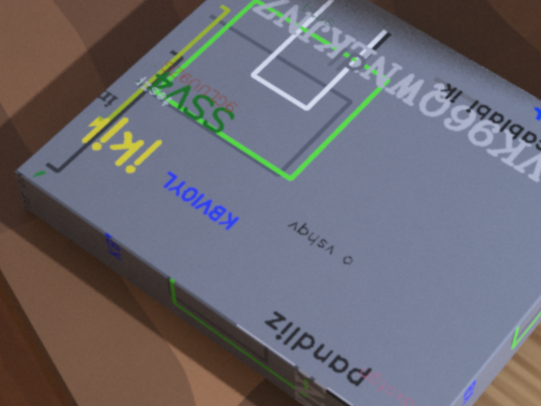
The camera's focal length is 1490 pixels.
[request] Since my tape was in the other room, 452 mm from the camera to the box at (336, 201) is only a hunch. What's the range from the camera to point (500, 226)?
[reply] approx. 535 mm
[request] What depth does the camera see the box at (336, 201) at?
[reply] approx. 542 mm
